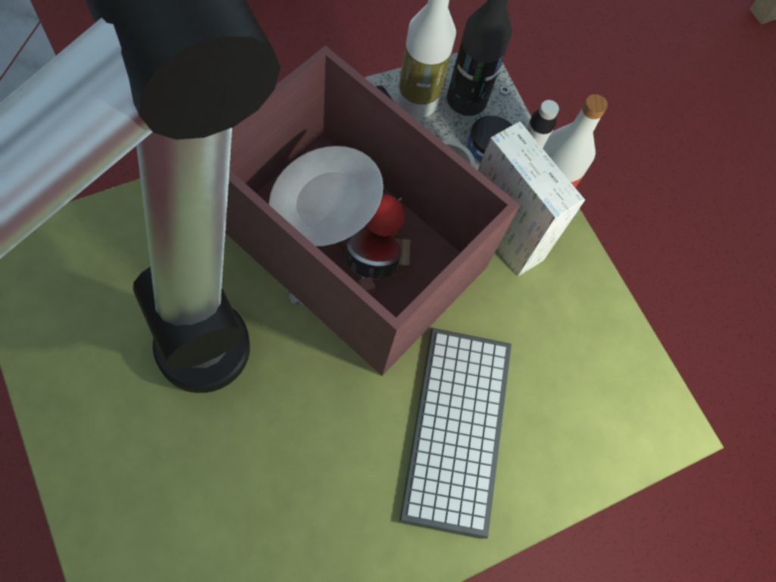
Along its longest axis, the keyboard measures 29.8 cm.
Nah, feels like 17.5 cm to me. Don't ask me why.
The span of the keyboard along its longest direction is 29.8 cm.
